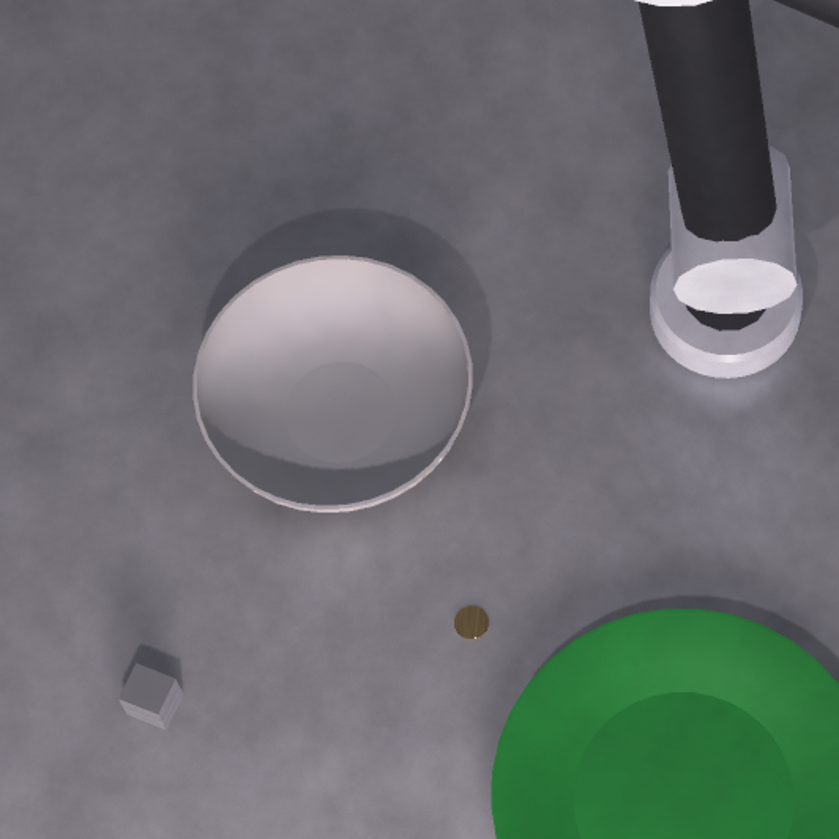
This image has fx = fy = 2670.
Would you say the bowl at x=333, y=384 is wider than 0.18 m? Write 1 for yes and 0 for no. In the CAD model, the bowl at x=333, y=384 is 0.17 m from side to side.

0

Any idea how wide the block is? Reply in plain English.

0.03 m wide.

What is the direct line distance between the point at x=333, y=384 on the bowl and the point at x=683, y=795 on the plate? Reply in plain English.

0.35 m

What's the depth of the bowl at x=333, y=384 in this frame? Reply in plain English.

That's 1.7 m.

